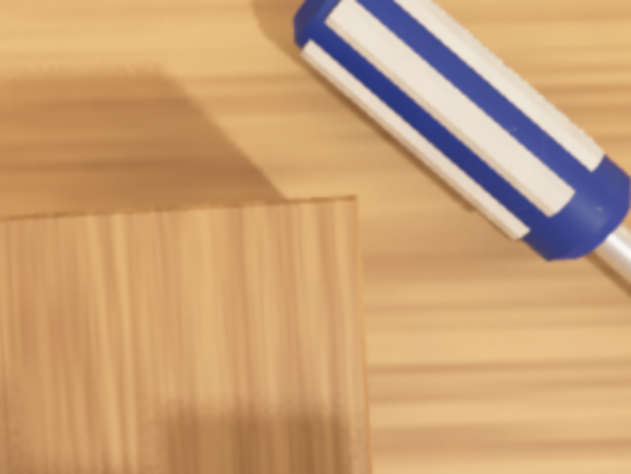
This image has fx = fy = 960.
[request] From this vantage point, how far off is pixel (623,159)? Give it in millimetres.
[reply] 186 mm
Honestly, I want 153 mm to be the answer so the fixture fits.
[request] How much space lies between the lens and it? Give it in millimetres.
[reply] 186 mm
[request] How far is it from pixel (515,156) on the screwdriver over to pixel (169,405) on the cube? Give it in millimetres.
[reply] 72 mm
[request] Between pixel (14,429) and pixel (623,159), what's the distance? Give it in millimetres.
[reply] 121 mm
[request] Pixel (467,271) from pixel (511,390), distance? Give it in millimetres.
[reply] 23 mm
